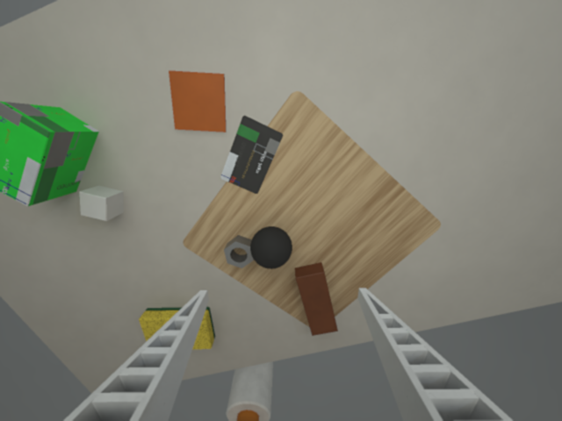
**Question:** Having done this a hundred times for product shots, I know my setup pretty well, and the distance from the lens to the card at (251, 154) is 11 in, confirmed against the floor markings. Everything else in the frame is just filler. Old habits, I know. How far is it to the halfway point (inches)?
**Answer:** 5.5

